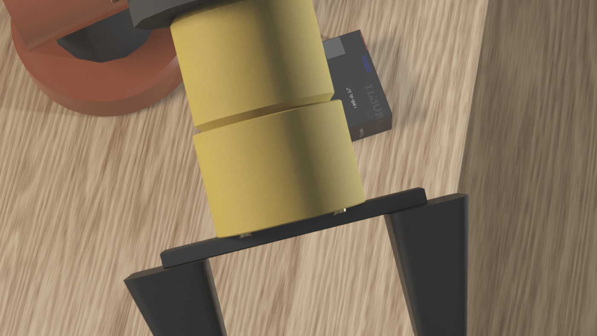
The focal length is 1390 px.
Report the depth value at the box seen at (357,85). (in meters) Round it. 0.94
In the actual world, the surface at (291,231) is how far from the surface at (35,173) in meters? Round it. 0.5
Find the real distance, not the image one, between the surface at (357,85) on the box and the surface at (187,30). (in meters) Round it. 0.46
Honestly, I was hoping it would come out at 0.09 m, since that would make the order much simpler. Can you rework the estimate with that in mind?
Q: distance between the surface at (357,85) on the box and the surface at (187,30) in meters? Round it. 0.46
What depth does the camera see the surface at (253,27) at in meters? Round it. 0.48
